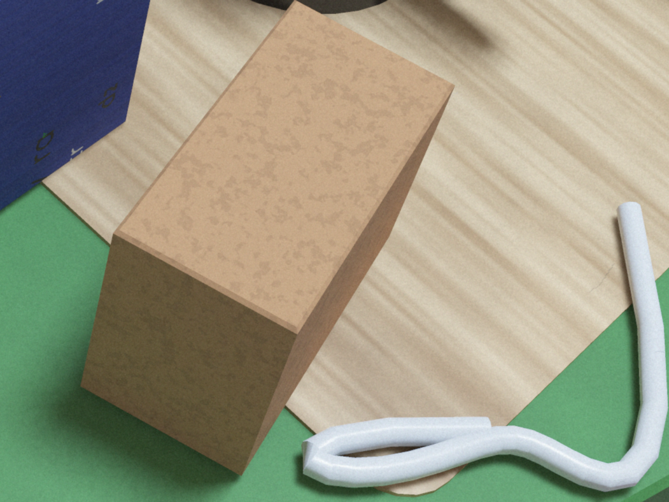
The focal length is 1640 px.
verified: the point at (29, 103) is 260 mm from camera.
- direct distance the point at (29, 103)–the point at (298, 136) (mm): 45
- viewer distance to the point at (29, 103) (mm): 260
